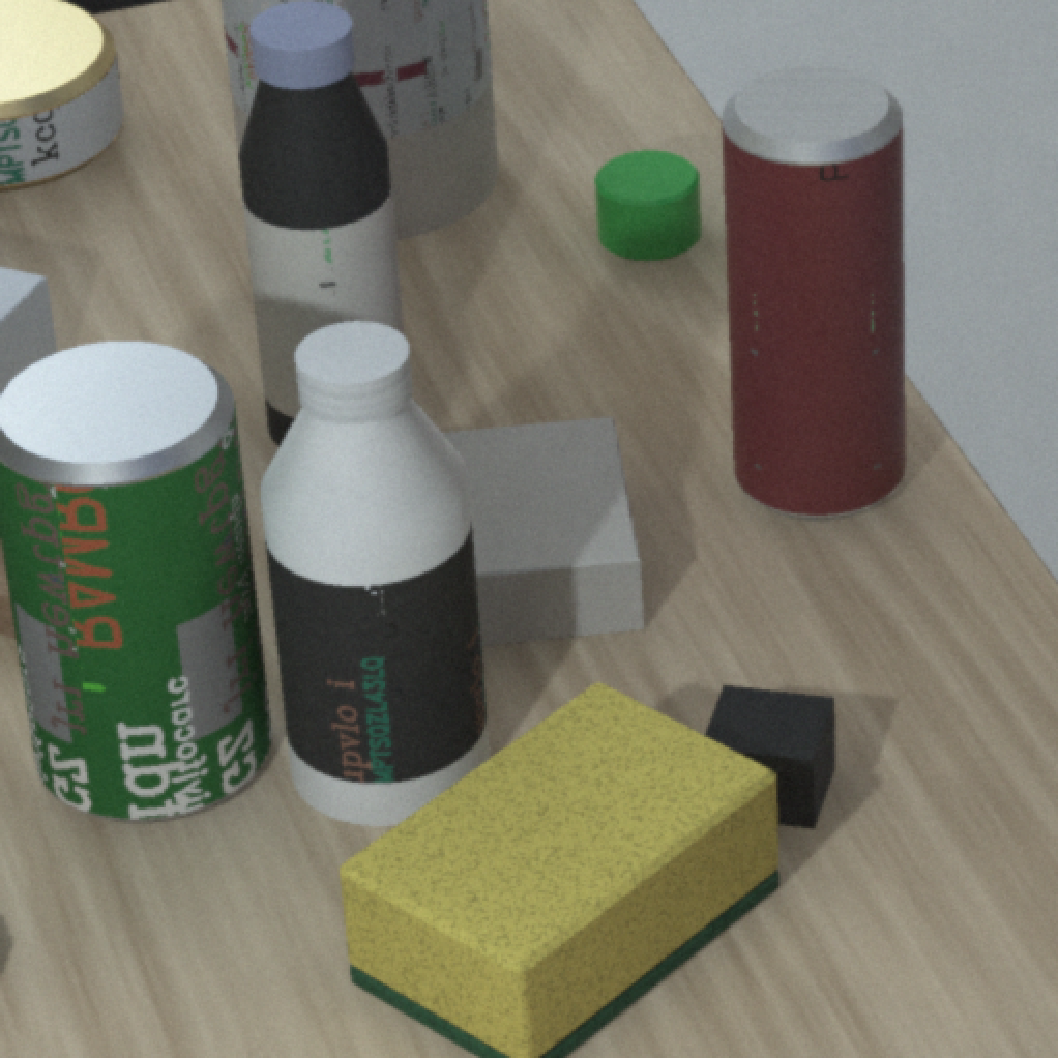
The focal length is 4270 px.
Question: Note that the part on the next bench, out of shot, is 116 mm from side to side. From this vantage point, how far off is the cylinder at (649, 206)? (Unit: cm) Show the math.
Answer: True size ≈ 3.4 cm
Opposite edges: (597, 206), (700, 206)
Size in pixels = 700 − 597 = 103 px
Distance = focal length × true size ÷ size in pixels = 4270 × 3.4 ÷ 103 = 141.0 cm
